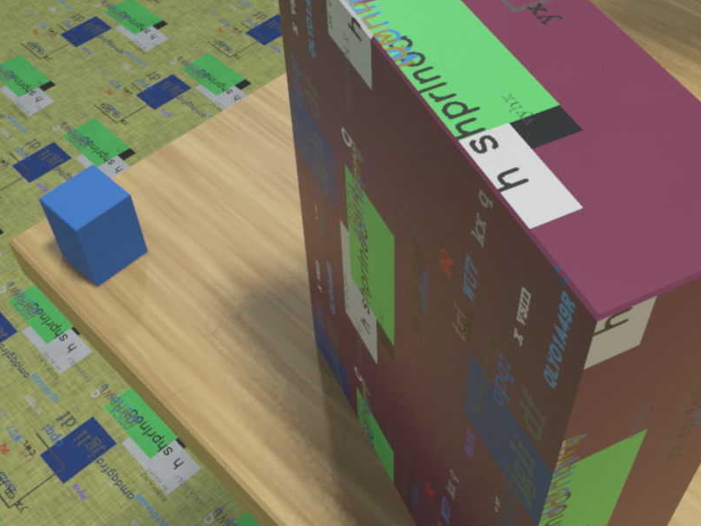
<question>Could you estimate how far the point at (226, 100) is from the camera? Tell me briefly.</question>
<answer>Roughly 1890mm from the viewpoint.</answer>
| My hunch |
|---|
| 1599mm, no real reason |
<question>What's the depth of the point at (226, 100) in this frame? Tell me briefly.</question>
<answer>It's 1890mm away.</answer>
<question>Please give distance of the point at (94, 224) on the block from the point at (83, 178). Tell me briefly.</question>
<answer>Just about 29mm.</answer>
